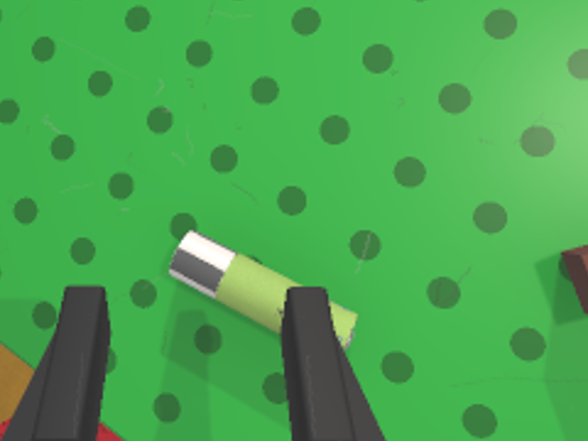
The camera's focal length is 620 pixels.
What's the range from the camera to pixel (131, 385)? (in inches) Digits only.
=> 9.3
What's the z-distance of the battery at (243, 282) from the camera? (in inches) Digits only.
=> 8.4
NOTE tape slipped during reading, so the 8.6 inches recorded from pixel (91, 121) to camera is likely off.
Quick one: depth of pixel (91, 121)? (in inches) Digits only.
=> 9.4
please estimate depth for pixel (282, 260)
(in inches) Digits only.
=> 9.1
